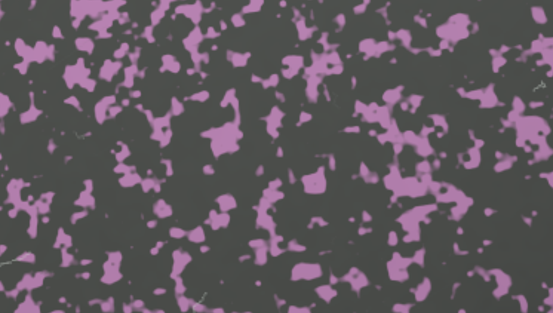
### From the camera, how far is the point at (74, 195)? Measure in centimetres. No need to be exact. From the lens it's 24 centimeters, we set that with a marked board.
24

